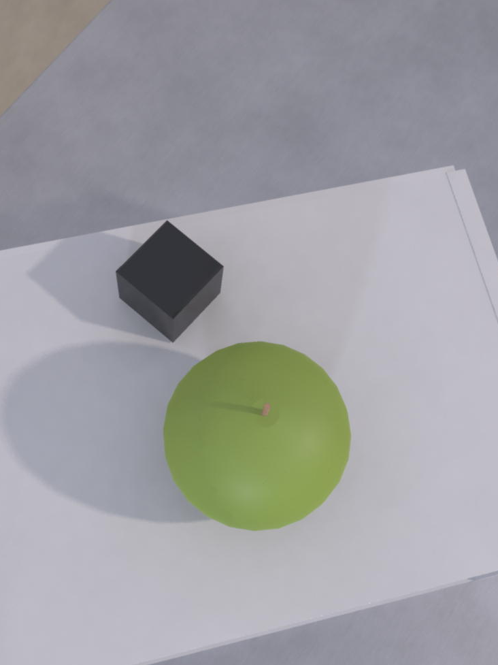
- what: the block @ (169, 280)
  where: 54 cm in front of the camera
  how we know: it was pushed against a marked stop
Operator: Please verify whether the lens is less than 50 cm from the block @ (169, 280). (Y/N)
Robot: N
